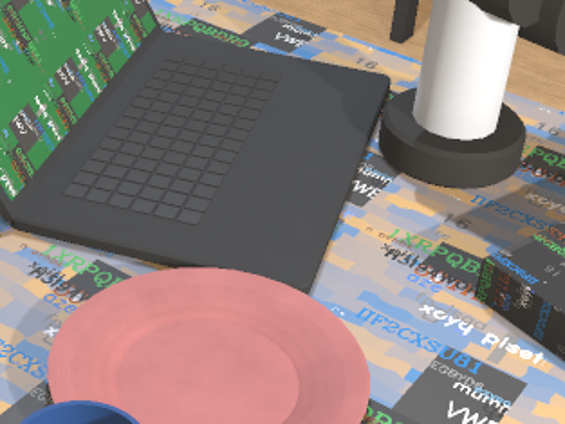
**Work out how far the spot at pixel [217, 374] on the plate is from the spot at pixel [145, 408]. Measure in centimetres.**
6

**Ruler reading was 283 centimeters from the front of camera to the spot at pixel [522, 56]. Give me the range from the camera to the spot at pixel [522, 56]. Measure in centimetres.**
283

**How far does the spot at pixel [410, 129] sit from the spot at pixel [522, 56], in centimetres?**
191

